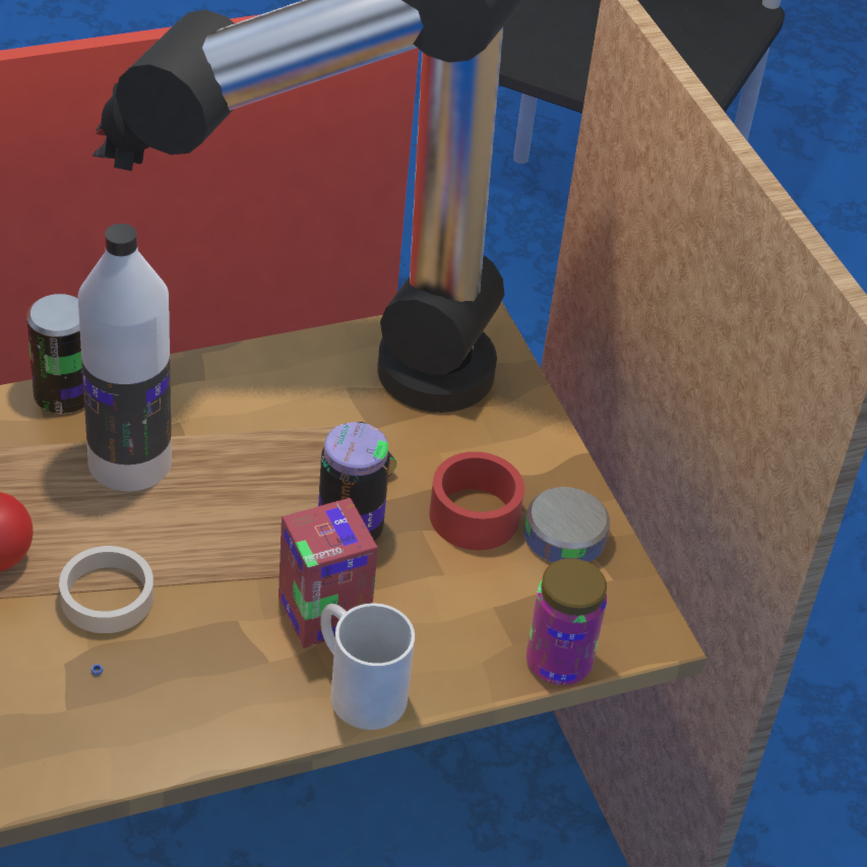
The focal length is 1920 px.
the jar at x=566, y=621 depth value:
5.8 ft
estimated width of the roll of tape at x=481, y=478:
0.3 ft
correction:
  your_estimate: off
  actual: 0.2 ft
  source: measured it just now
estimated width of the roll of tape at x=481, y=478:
0.2 ft
